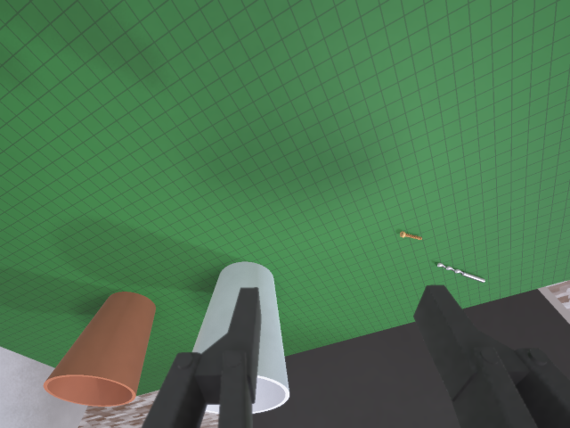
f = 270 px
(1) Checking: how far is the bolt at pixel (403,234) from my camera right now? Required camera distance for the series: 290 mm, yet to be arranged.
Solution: Approximately 256 mm.
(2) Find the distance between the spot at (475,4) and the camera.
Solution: Approximately 153 mm.
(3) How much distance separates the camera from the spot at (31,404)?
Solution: Approximately 481 mm.
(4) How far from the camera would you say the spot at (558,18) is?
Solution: Approximately 158 mm.
